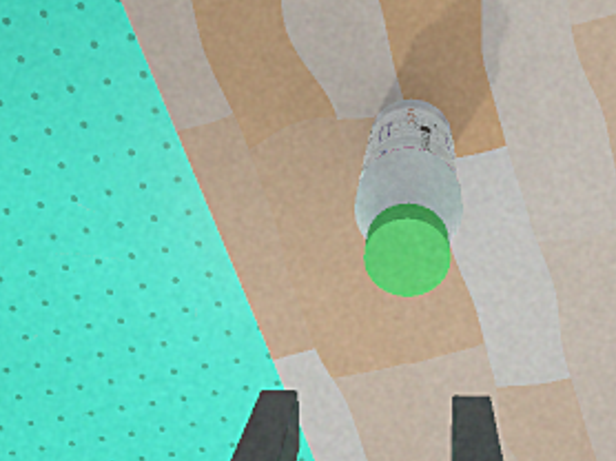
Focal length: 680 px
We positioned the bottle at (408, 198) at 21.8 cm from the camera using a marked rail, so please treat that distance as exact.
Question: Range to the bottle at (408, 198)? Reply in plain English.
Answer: The answer is 21.8 cm.

